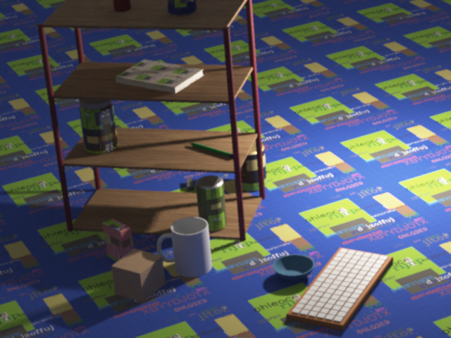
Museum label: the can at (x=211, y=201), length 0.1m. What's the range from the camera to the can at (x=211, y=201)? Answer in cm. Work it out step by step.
Real size ≈ 10.0 cm (from the question)
Edge pixels: (208, 175), (213, 230)
Apparent size = √((213 - 208)² + (230 - 175)²) = 55 px
Focal length ≈ 1320 px
Distance from the camera = focal length · real size / apparent size = 1320 · 10.0 / 55 = 240.0 cm
